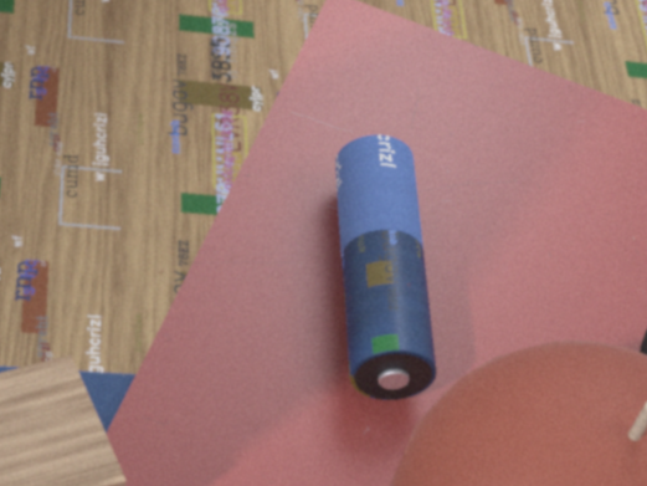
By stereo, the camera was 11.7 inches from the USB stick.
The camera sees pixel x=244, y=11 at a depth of 57.2 inches.
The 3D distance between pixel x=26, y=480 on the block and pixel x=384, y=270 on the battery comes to 4.4 inches.
